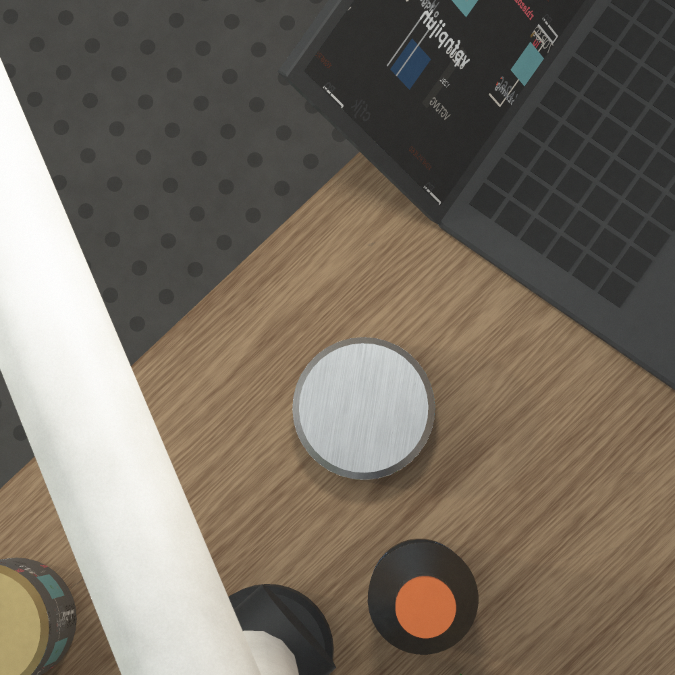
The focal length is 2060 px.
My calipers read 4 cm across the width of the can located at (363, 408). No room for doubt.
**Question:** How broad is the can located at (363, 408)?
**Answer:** From what you told me, 4 cm.

